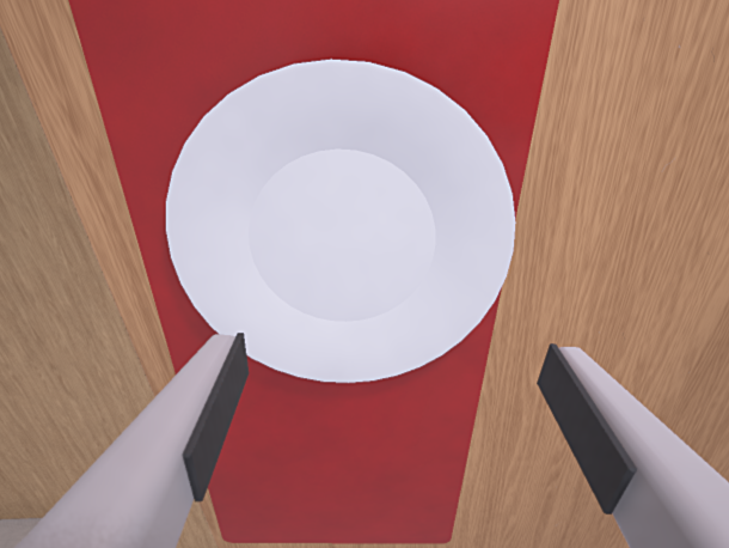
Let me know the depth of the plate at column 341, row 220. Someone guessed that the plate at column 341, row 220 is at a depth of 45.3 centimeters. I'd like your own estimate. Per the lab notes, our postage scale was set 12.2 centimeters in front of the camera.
24.1 centimeters
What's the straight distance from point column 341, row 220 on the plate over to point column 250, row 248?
5.9 centimeters
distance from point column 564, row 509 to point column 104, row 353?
156.5 centimeters
